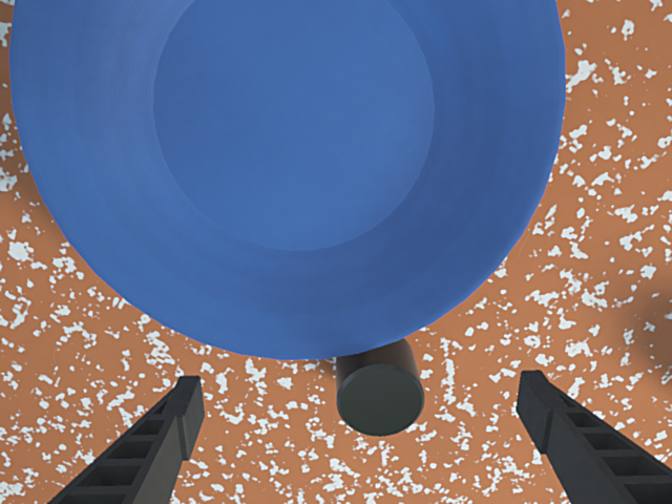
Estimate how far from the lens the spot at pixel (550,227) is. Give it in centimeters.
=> 21cm.
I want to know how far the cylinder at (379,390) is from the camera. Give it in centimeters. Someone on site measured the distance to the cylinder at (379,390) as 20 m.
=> It looks closer to 20.2cm, so I'd double-check that 20 m.
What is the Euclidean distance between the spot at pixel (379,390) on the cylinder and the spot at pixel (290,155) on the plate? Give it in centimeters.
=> 9.9cm.
